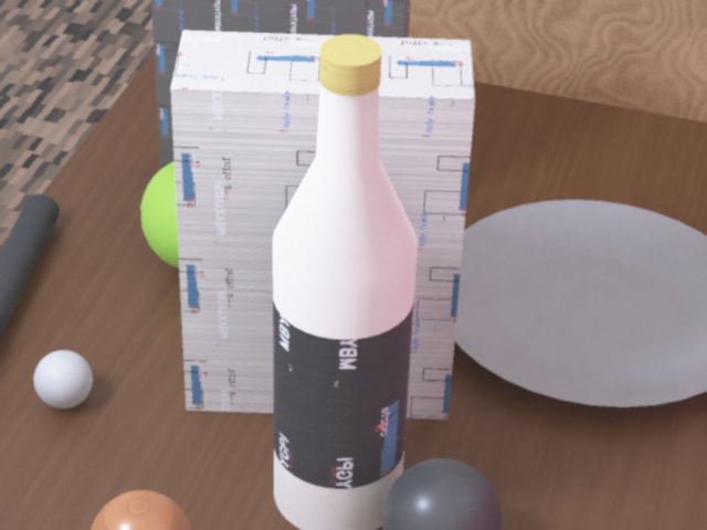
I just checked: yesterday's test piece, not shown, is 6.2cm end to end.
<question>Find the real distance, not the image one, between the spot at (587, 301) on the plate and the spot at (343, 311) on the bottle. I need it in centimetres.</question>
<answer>About 32.1cm apart.</answer>
